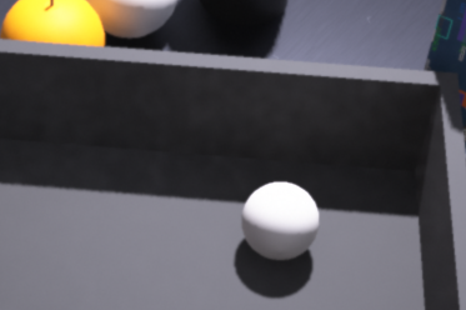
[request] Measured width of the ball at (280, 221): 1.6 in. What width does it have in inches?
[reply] 1.6
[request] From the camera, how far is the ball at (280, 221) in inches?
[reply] 30.5
